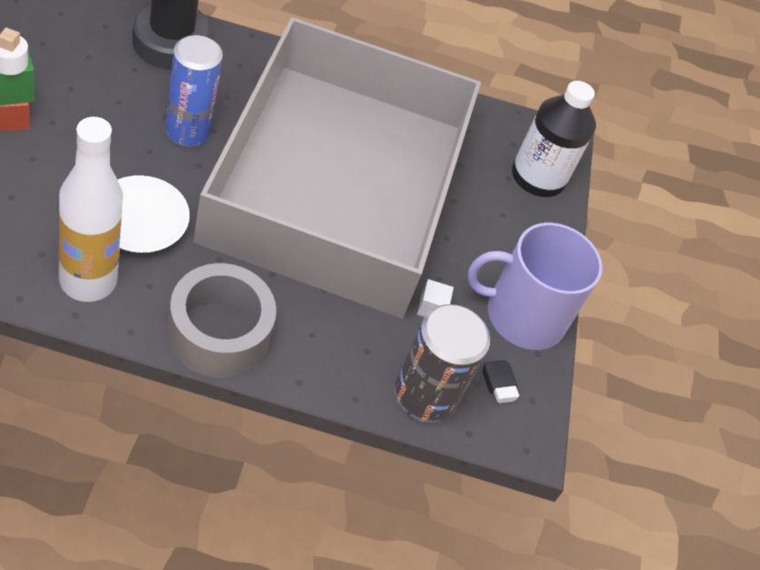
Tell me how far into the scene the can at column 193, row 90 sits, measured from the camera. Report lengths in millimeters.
That's 1247 mm.
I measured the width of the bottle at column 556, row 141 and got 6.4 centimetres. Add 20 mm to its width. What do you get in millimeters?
Going by the figure you gave, it's 84 mm.
